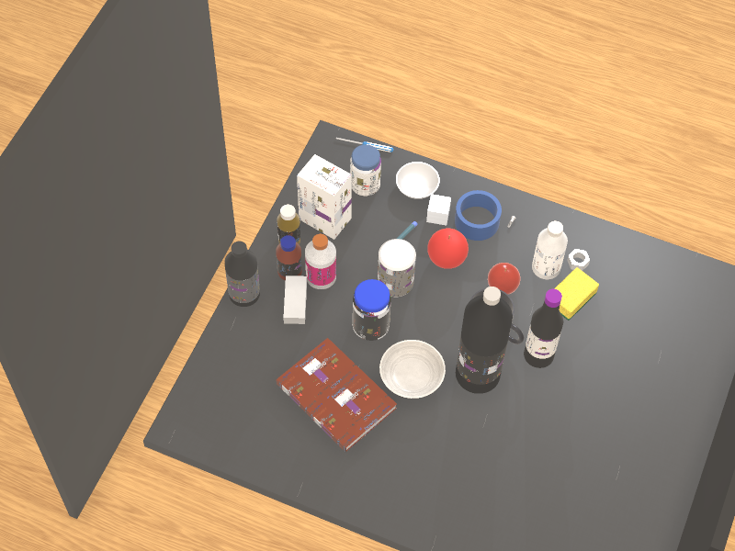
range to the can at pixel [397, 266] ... 2.78 m.
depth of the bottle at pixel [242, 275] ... 2.75 m.
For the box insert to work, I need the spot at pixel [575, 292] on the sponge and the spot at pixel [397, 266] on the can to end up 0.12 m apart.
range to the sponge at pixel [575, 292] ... 2.84 m.
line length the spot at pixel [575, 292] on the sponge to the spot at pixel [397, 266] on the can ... 0.37 m.
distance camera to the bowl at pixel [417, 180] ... 3.01 m.
